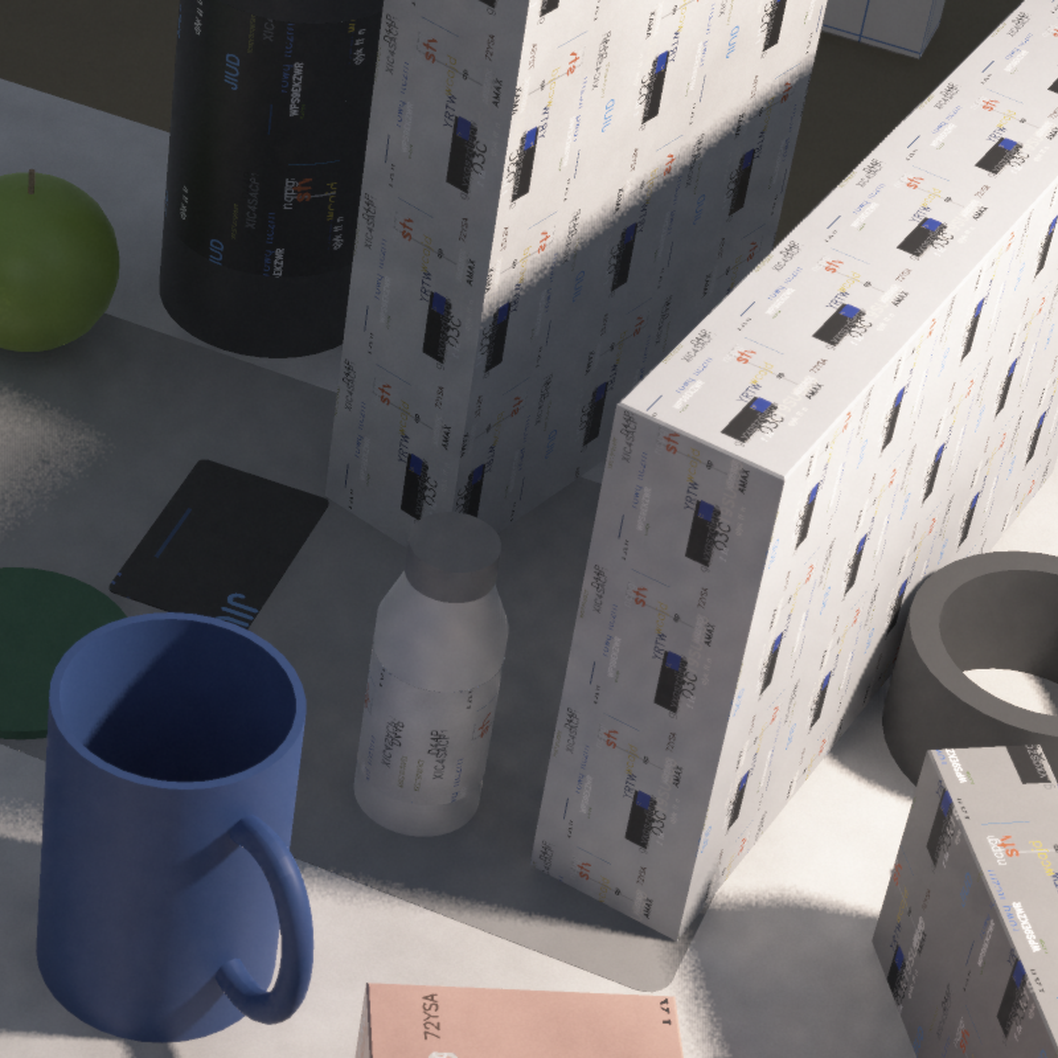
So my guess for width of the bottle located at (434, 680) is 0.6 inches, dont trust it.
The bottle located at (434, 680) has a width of 1.7 inches.
